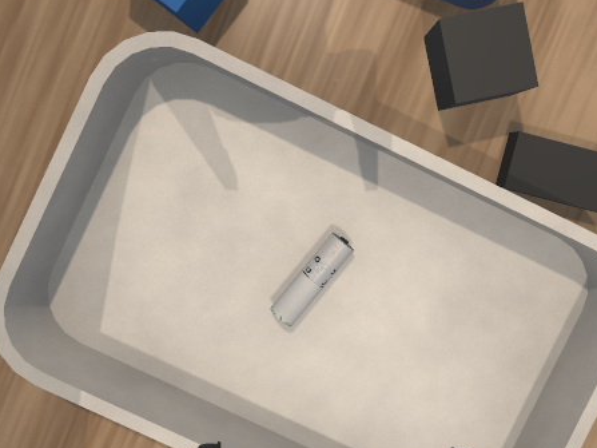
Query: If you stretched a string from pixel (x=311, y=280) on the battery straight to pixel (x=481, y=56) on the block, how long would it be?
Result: 5.2 inches
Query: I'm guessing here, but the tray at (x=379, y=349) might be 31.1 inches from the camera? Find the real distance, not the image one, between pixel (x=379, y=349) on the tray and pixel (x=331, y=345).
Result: 1 inch
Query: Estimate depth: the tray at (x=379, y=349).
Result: 11.6 inches
